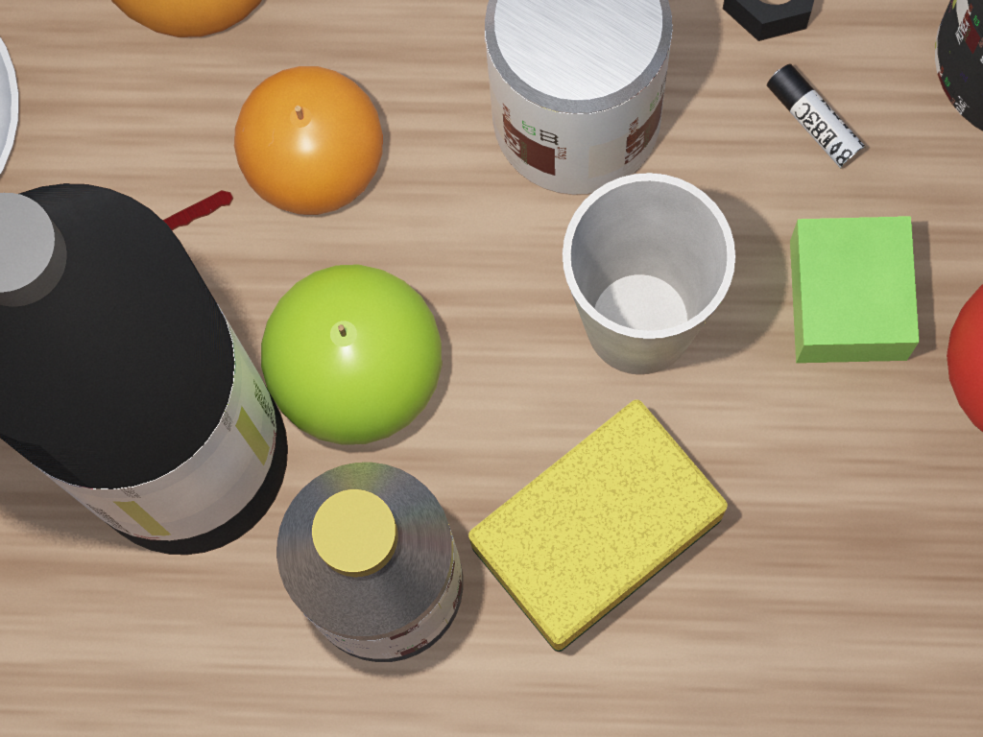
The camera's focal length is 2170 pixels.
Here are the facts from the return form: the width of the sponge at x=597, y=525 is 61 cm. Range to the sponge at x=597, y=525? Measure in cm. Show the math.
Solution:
61 cm can't be right, so I'll go by the picture.
Real size ≈ 6.1 cm
Edge pixels: (551, 466), (645, 582)
Apparent size = sqrt((645 - 551)^2 + (582 - 466)^2) = 149 px
Distance = focal length * real size / apparent size = 2170 * 6.1 / 149 = 88.8 cm
